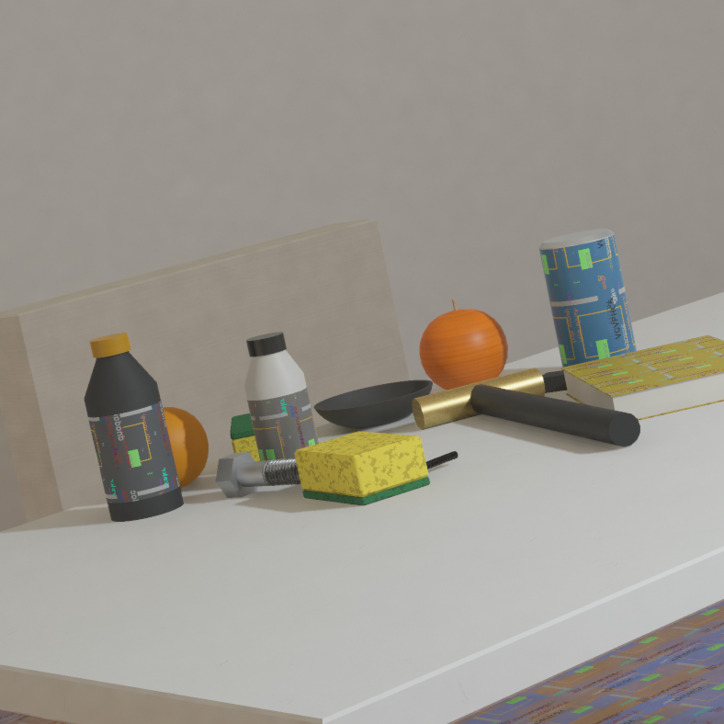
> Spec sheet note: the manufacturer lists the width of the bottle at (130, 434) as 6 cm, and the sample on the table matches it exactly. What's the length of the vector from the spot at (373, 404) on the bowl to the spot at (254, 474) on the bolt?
Between the spot at (373, 404) on the bowl and the spot at (254, 474) on the bolt, the distance is 22 cm.
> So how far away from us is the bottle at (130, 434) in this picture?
The distance from the camera to the bottle at (130, 434) is 185 cm.
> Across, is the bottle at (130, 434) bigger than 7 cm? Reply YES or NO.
NO
